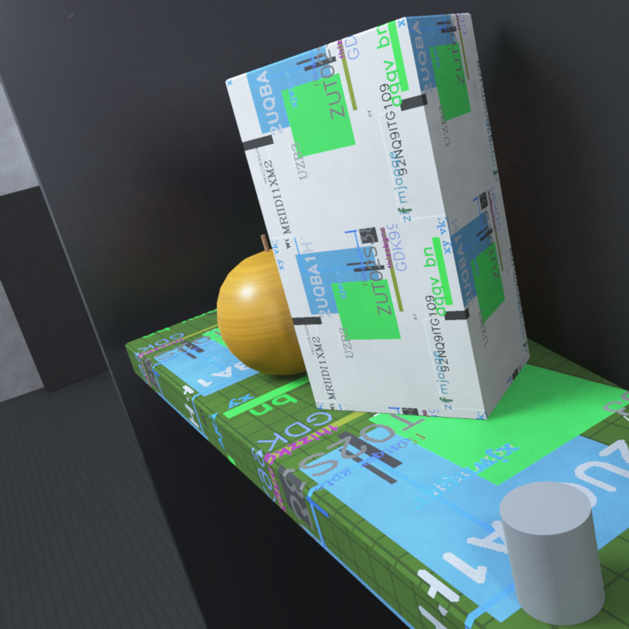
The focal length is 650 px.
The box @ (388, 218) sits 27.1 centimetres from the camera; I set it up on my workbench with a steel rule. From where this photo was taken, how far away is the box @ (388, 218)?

27.1 centimetres

